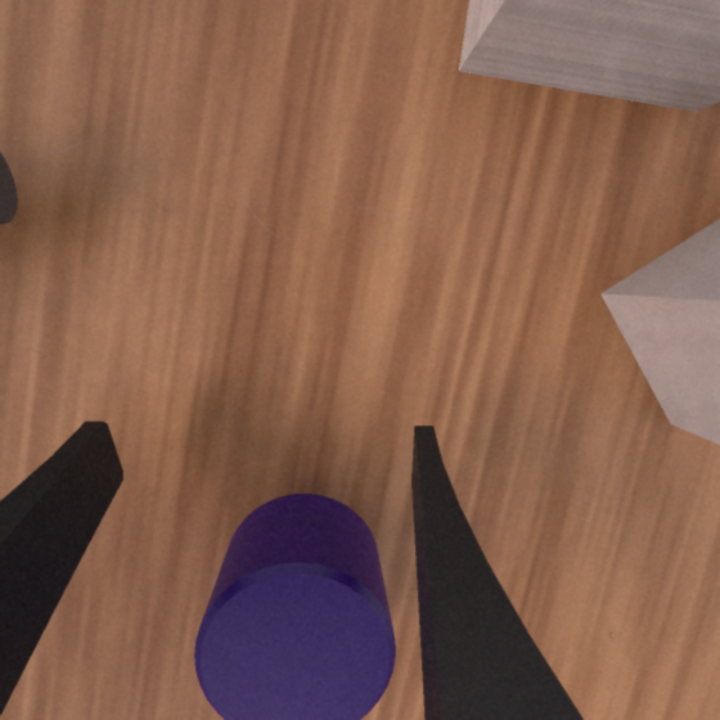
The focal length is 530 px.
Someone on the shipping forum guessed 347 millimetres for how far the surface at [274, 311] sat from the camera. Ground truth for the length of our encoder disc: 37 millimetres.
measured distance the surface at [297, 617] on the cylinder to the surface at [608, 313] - 100 millimetres.
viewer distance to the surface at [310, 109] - 119 millimetres.
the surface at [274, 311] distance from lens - 126 millimetres.
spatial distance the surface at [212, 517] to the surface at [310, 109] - 100 millimetres.
